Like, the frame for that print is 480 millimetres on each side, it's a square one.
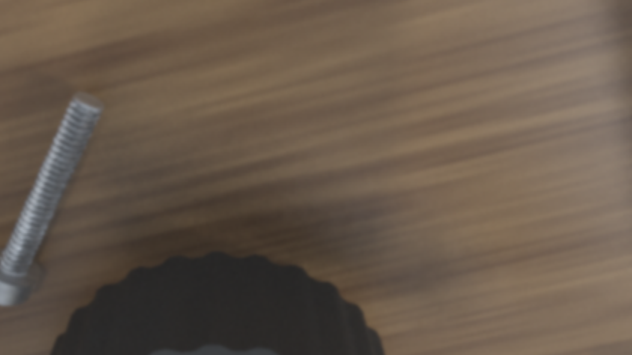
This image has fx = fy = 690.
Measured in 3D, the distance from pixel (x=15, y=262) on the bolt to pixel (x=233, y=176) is 31 millimetres.
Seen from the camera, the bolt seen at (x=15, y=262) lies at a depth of 88 millimetres.
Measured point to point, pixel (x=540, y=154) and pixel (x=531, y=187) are 5 millimetres apart.
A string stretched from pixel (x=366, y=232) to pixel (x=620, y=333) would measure 45 millimetres.
